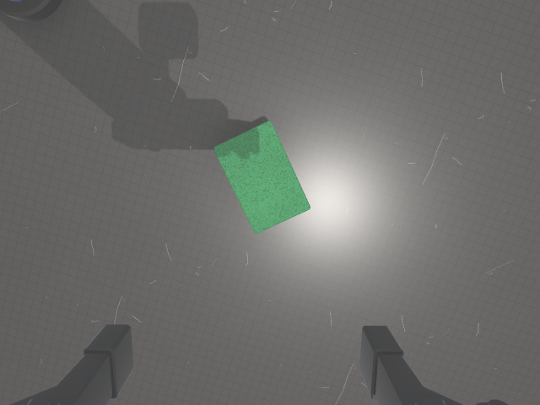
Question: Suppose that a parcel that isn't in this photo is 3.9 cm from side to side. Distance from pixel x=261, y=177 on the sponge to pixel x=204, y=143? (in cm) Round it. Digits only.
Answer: 8

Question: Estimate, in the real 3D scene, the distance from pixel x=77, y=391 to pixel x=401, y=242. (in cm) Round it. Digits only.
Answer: 42

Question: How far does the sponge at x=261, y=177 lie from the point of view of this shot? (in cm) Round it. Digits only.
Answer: 40

